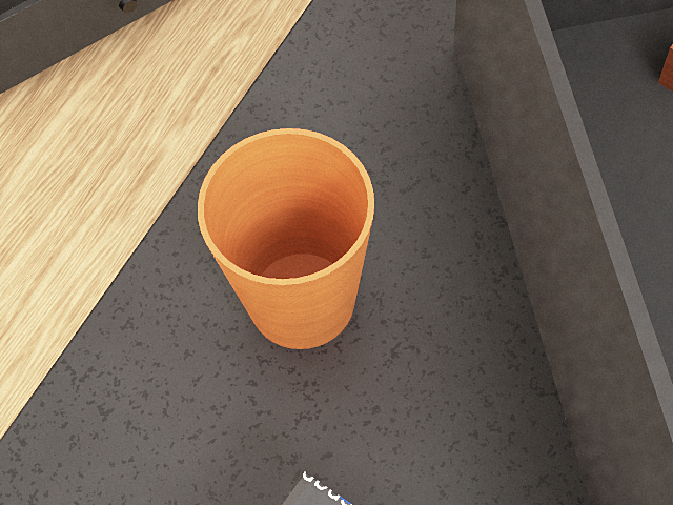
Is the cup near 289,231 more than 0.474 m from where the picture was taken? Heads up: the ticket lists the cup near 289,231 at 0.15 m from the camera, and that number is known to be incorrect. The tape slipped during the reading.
Yes
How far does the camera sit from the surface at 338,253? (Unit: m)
About 0.666 m
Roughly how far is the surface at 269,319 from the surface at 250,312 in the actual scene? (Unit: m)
About 0.019 m
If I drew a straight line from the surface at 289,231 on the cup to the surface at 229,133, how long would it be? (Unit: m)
About 0.092 m
